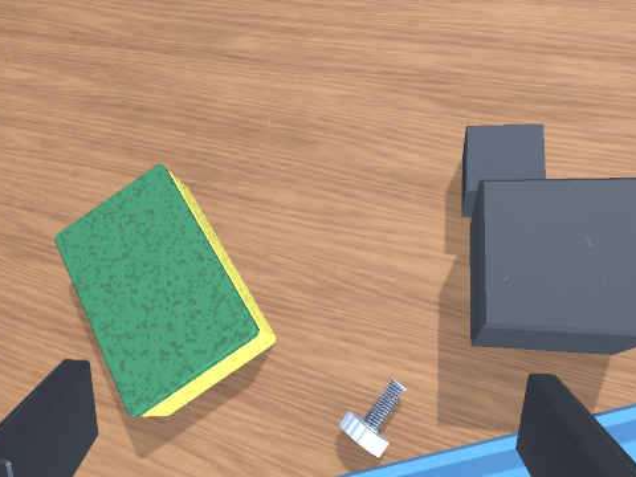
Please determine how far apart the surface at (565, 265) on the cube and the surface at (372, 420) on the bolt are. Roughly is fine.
The distance is about 4 in.
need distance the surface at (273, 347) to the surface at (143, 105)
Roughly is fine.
Roughly 6 in in a straight line.
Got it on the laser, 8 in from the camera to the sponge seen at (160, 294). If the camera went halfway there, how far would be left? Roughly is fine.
That would be 4 in.
